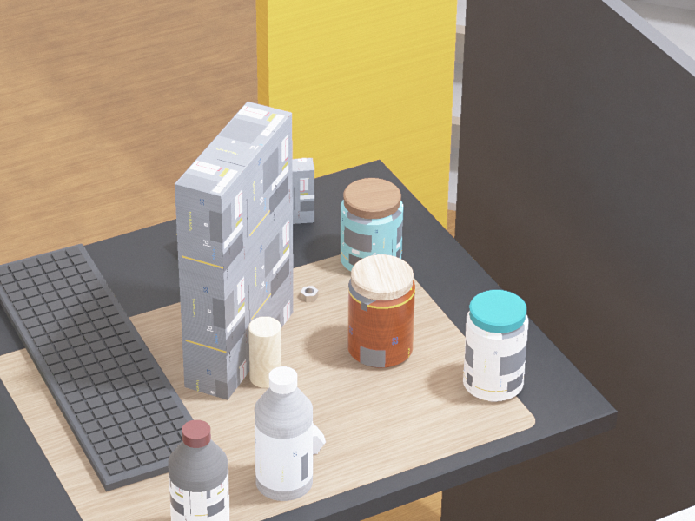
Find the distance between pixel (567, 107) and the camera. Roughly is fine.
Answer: 2.7 meters
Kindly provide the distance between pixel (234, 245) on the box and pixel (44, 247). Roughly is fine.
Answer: 1.7 meters
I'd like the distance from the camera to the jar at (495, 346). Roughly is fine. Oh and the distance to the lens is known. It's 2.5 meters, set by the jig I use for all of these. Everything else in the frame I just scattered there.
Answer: 2.5 meters
